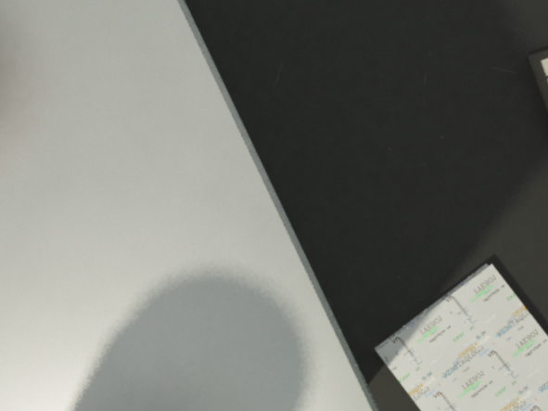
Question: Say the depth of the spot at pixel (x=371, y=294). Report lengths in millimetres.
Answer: 756

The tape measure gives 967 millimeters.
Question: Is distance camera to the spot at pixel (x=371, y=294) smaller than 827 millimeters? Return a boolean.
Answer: false

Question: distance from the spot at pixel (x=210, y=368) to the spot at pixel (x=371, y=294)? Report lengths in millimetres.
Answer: 631

